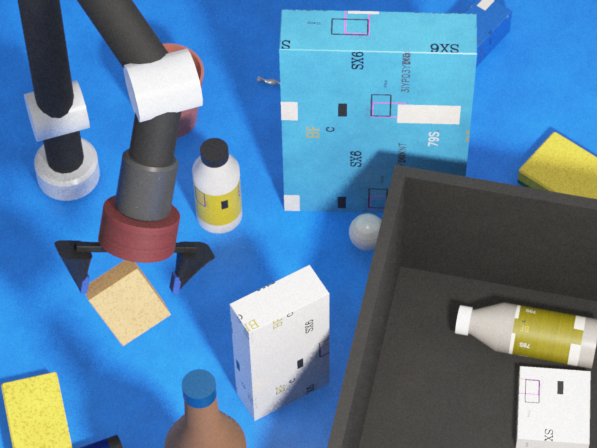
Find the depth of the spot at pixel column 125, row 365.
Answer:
about 217 cm
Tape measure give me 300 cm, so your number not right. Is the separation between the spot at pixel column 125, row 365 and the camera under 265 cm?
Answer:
no
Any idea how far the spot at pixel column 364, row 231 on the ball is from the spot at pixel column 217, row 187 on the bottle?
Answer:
about 23 cm
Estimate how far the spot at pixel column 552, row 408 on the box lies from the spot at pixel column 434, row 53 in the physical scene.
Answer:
about 53 cm
